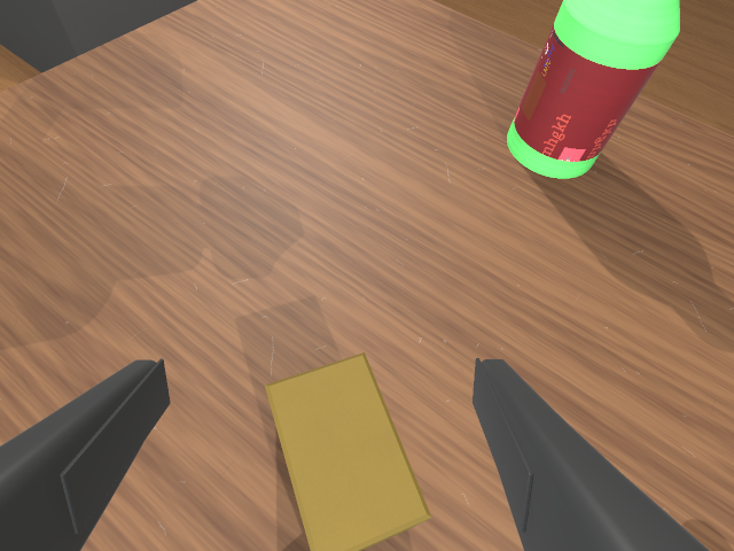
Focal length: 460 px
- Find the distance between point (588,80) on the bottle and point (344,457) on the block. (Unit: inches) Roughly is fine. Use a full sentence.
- The Euclidean distance from point (588,80) on the bottle to point (344,457) on the block measures 9 inches.
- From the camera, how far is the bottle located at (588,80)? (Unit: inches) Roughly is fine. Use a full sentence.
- The bottle located at (588,80) sits 10 inches from the camera.
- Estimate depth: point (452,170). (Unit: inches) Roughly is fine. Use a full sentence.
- The camera sees point (452,170) at a depth of 12 inches.
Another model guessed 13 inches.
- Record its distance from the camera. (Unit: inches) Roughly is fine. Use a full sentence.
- The distance between the lens and point (452,170) is 12 inches.
